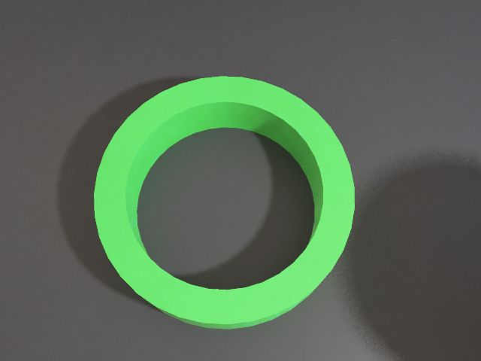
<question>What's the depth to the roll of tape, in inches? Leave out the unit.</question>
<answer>8.7</answer>
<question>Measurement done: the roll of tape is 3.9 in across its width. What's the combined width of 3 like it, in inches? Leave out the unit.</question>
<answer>11.7</answer>
